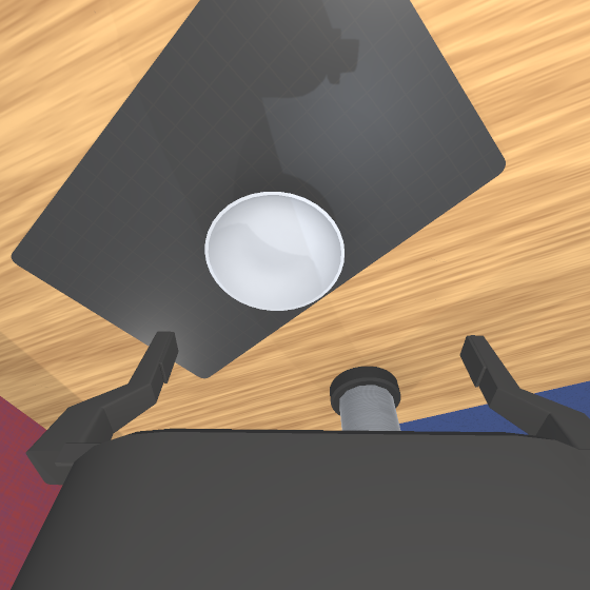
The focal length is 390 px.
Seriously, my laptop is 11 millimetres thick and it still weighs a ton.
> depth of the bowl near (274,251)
382 millimetres
